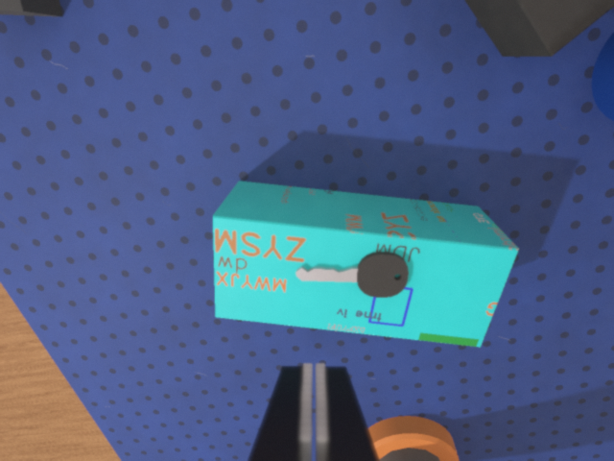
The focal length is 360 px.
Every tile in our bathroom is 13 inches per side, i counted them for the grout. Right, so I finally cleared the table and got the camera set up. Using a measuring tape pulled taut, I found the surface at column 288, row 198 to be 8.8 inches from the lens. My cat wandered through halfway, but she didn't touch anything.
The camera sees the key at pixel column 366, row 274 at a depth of 7.7 inches.
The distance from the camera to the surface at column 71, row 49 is 8.5 inches.
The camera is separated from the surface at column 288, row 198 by 8.8 inches.
